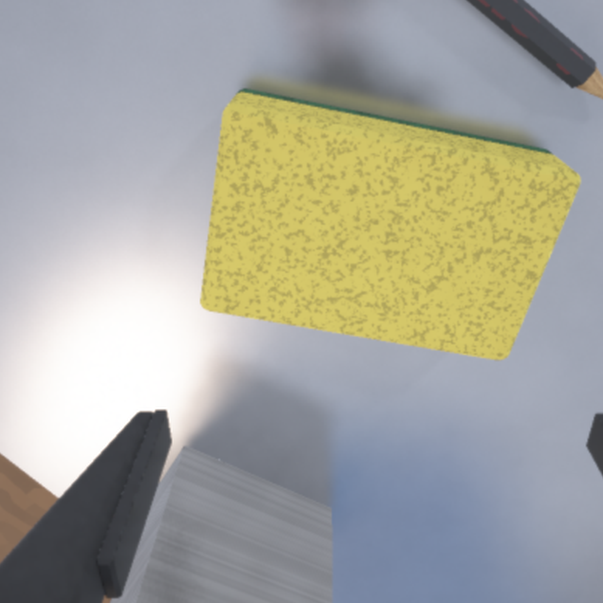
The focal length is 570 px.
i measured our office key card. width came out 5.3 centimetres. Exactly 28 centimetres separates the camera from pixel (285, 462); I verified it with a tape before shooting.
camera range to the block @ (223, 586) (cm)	23.4
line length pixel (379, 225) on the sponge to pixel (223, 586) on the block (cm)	15.5
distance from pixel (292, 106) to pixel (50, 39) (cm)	8.4
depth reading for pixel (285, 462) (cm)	28
